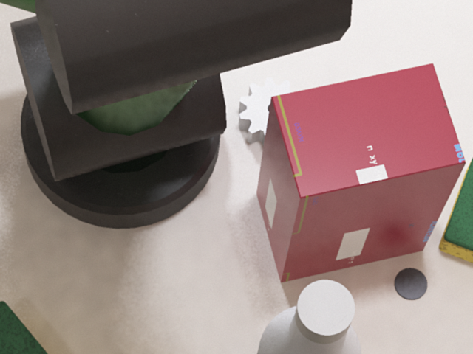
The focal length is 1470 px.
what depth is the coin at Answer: 101 cm.
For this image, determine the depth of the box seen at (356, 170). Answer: 86.7 cm.
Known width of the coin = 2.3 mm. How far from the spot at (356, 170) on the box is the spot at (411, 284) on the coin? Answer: 17 cm.
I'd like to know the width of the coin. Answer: I think there's been a mix-up: it looks like 2.3 cm, not 2.3 mm.
